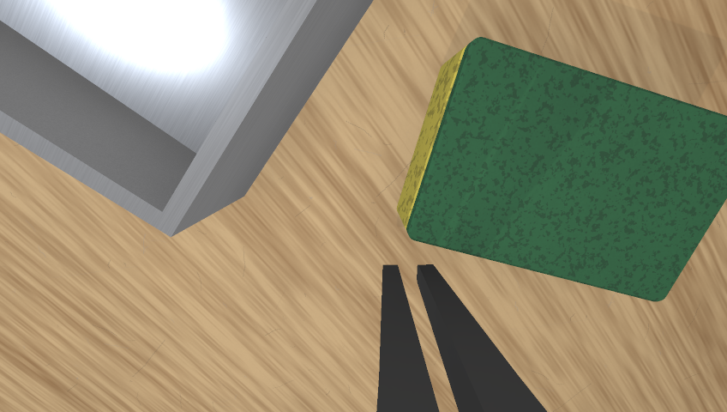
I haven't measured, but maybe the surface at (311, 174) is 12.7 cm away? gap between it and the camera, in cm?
13.5 cm
